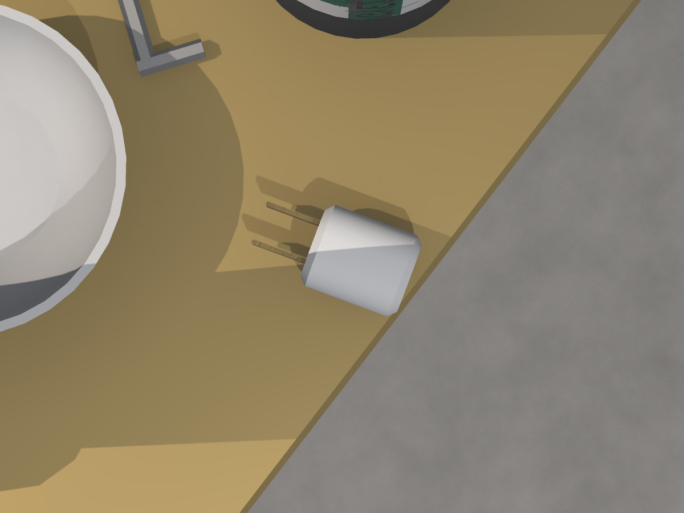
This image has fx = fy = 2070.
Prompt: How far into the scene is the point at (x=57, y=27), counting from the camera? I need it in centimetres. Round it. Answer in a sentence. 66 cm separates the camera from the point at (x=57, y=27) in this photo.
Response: In camera coordinates, the point at (x=57, y=27) has a depth of 66 cm.

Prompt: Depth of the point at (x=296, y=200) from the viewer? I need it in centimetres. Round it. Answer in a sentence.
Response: Relative to the camera, the point at (x=296, y=200) sits at a depth of 66 cm.

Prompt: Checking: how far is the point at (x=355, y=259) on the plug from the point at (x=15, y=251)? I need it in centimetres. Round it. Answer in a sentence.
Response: Measured in 3D, the distance from the point at (x=355, y=259) on the plug to the point at (x=15, y=251) is 11 cm.

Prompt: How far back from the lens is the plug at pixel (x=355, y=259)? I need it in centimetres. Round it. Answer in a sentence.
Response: The z-distance from the camera to the plug at pixel (x=355, y=259) is 64 cm.

